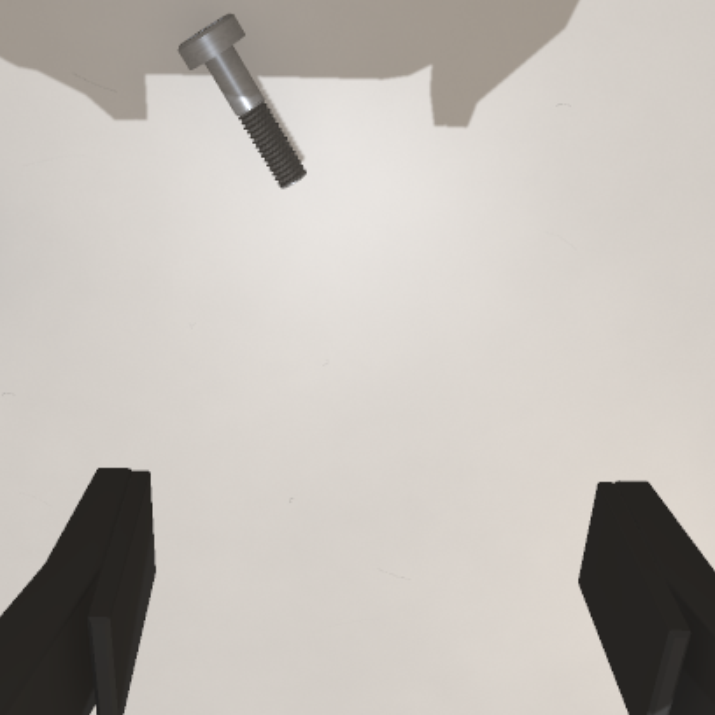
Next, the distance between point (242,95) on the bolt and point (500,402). about 110mm
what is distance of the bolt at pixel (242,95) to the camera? about 222mm
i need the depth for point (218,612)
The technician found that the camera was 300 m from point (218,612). 300 m can't be right. It looks like about 296mm.
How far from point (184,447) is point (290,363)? about 40mm
